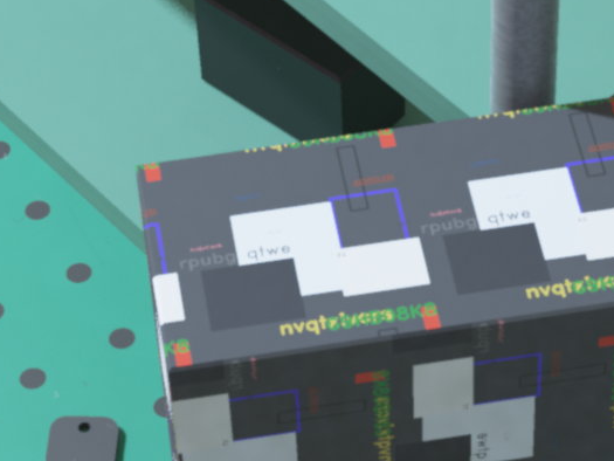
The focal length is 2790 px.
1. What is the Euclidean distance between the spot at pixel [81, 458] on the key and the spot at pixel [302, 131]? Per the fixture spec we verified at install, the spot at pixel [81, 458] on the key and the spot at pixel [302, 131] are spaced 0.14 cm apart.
0.14 cm can't be right. It looks like about 0.14 meters.
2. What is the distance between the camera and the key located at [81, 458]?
About 0.866 meters
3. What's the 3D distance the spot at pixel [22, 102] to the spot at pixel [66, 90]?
About 0.015 meters
